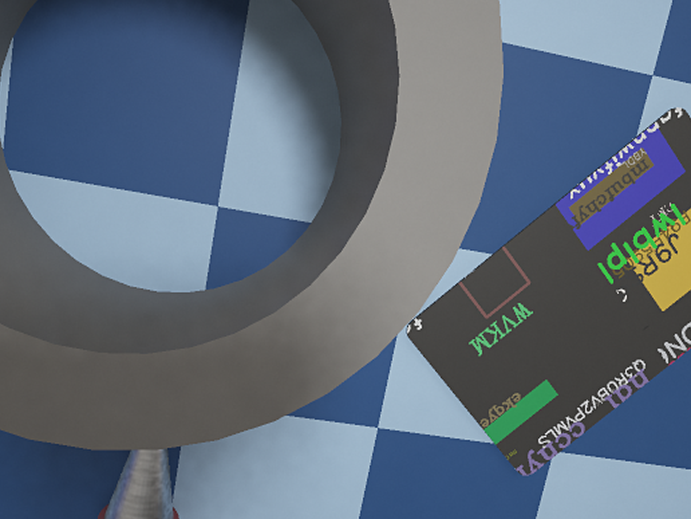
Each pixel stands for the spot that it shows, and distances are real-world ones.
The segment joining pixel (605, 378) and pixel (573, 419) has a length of 0.5 inches.
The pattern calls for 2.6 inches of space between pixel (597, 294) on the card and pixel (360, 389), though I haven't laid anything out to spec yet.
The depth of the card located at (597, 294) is 5.5 inches.
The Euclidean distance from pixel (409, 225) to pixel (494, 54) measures 1.1 inches.
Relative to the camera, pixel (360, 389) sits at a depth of 5.2 inches.
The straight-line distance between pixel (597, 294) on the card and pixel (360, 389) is 2.5 inches.
